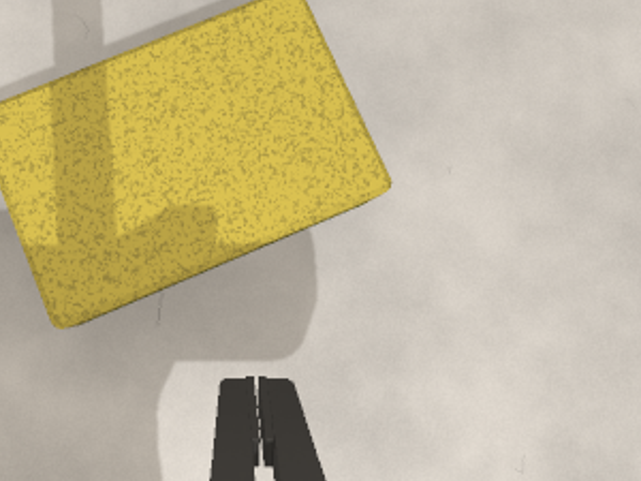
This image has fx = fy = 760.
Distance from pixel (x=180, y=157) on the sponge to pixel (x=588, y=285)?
roughly 146 mm
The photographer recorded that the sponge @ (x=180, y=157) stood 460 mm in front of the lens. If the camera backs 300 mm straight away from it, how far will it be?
It works out to 760 mm.
